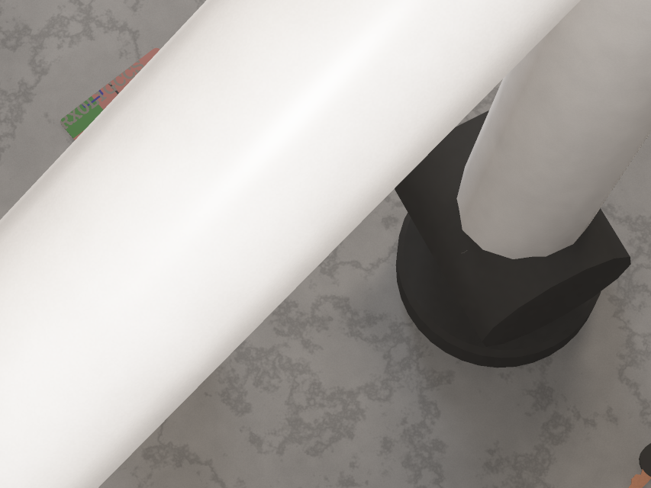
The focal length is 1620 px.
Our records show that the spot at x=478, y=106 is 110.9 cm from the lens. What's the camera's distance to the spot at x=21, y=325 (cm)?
45.9
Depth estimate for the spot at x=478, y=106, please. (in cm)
110.9
